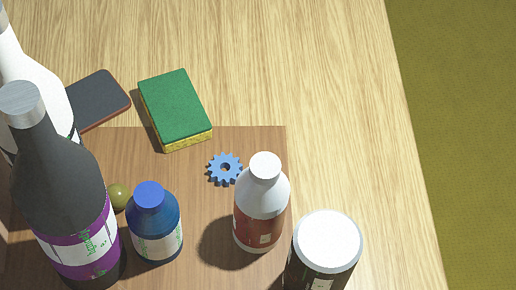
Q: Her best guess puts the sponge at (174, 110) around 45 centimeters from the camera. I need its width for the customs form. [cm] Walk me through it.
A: Depth ≈ 78.4 cm
Edge pixels: (150, 120), (199, 99)
Size in pixels = √((199 − 150)² + (120 − 99)²) = 53 px
Focal length ≈ 660 px
Actual size = depth × size in pixels / focal length = 78.4 × 53 / 660 = 6.3 cm
